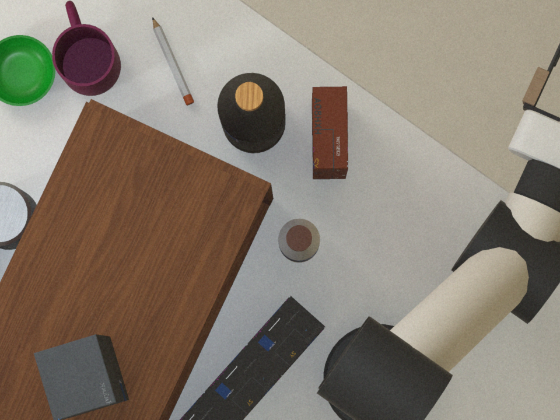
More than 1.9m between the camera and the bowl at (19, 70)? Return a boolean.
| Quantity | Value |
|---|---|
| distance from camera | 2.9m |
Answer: true
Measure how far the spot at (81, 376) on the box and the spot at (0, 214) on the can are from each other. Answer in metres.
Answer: It comes to 0.4m.
